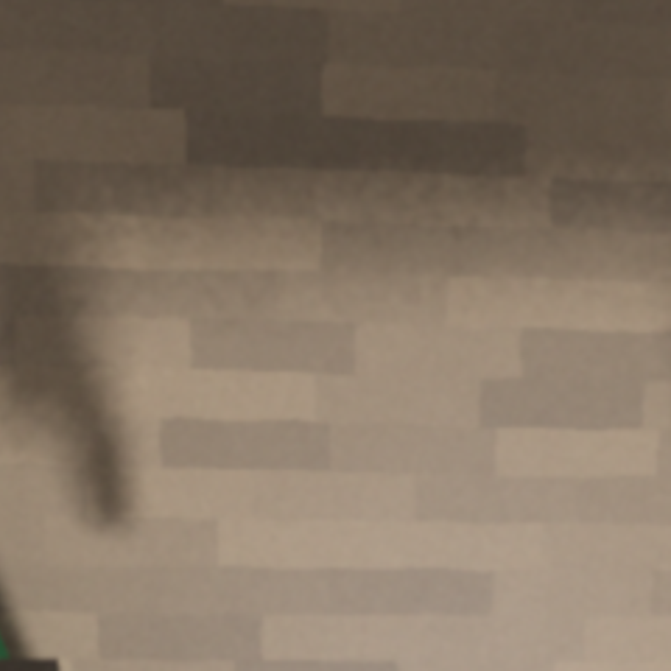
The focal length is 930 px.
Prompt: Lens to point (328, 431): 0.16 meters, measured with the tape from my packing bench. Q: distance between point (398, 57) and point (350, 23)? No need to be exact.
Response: It comes to 0.01 meters.

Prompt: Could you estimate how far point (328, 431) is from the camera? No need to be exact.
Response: 0.16 meters, as you mentioned.

